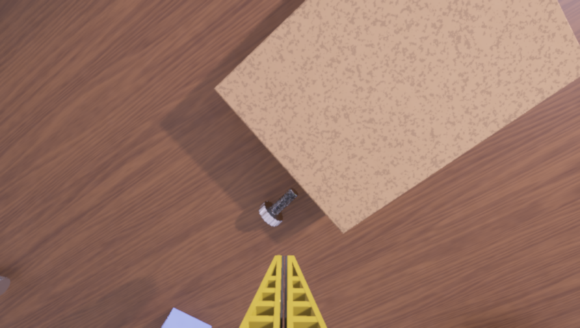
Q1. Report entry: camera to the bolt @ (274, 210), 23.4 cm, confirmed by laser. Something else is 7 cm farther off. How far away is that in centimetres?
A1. That would be 30.4 cm.

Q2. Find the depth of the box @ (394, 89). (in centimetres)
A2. That's 17.2 cm.

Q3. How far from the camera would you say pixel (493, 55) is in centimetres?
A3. That's 16.3 cm.

